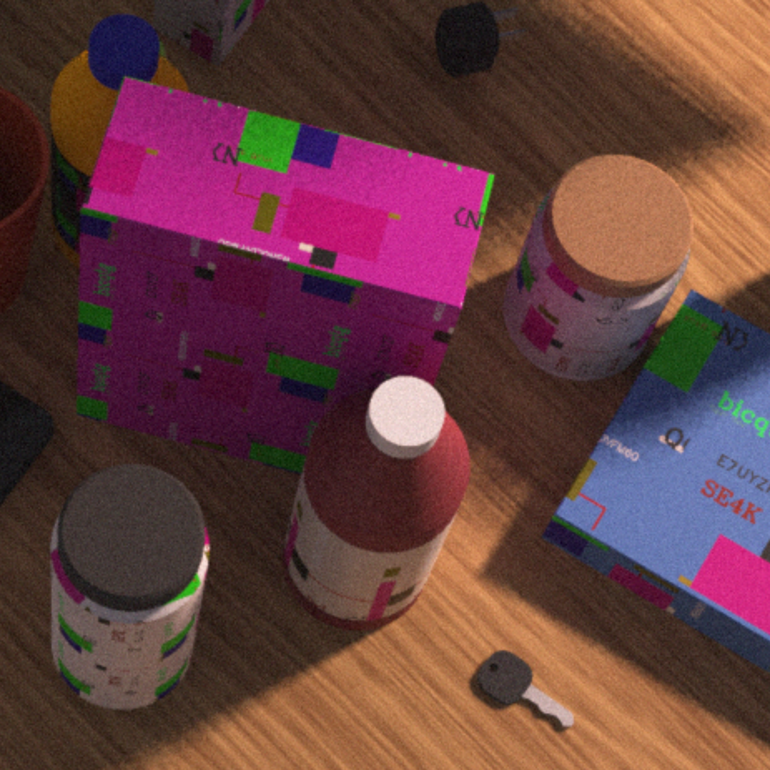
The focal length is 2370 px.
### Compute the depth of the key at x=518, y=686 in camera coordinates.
1080 millimetres

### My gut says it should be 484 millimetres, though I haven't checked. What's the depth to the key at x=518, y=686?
1080 millimetres

